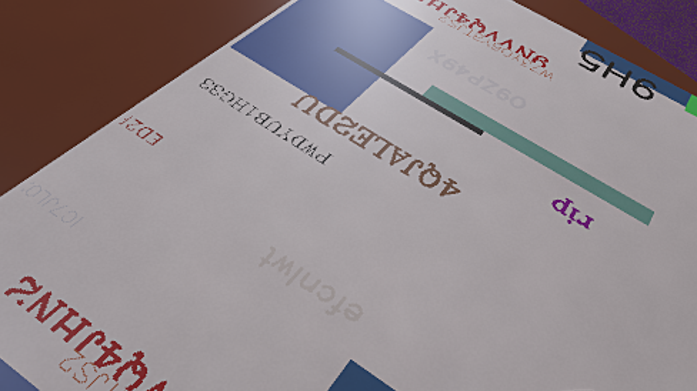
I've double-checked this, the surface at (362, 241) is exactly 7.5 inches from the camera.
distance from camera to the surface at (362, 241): 7.5 inches
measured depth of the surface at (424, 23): 10.3 inches
